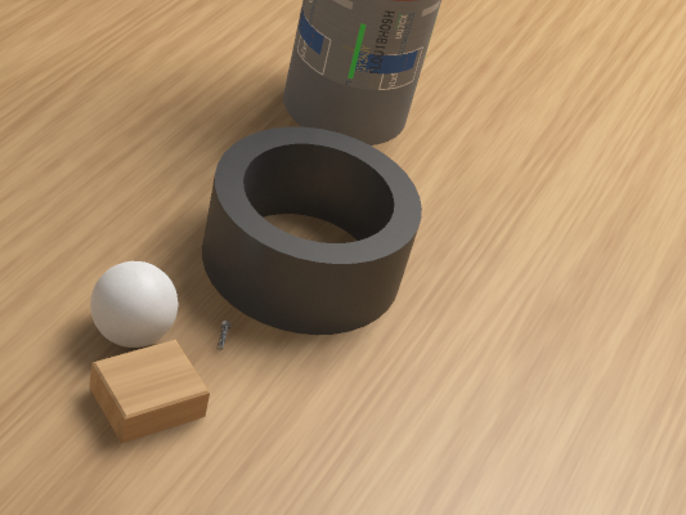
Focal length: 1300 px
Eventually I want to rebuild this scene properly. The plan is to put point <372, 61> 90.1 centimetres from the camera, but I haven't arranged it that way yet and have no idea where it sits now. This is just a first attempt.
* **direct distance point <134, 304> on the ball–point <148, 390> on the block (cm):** 4.1
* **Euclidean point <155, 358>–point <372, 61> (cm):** 23
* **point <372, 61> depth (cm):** 72
